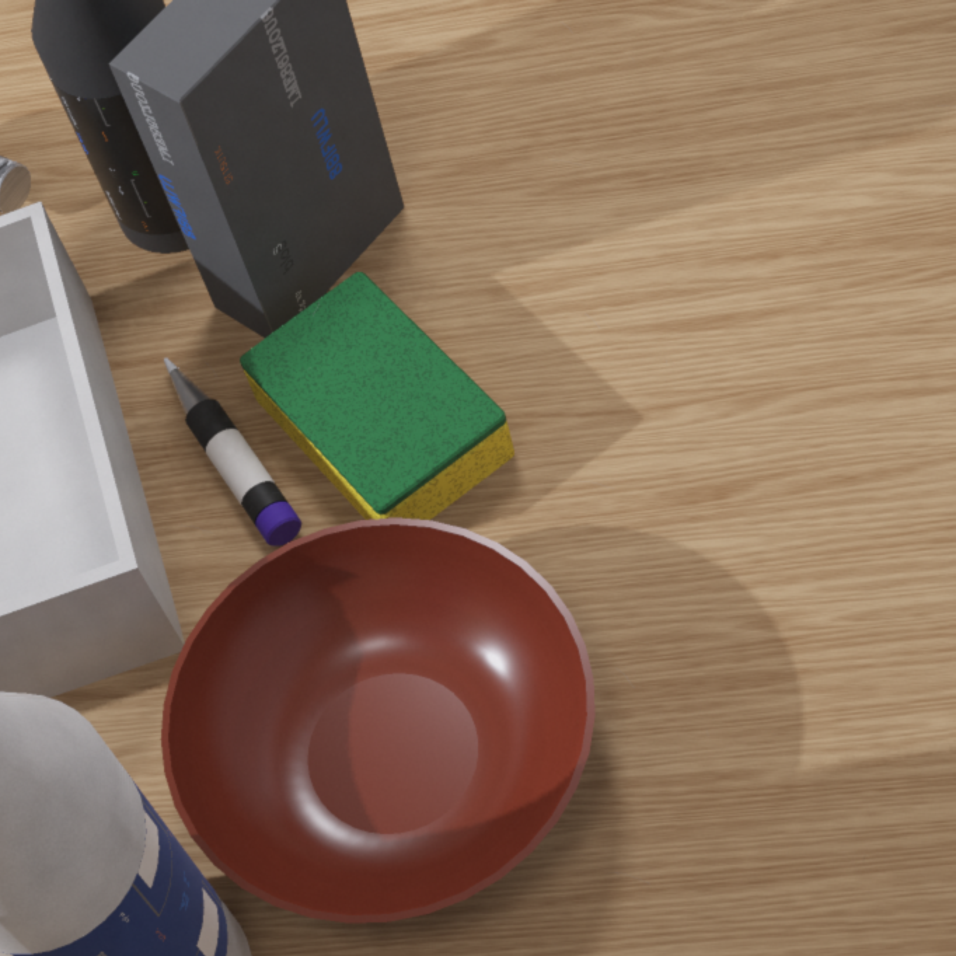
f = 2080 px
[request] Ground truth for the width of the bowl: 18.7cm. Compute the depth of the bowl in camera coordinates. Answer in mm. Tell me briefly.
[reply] 935 mm from the camera.
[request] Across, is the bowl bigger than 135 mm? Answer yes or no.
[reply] Yes.
